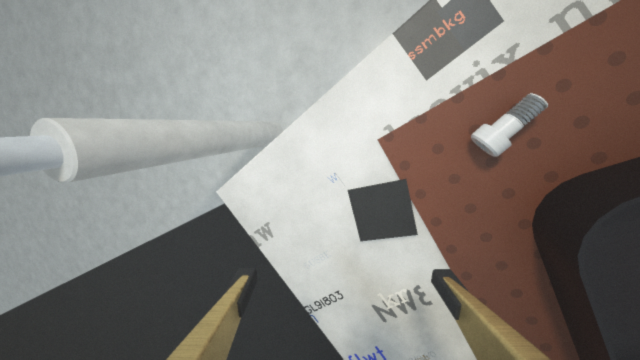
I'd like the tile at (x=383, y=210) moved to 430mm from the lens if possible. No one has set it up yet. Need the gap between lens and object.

Depth: 223mm.

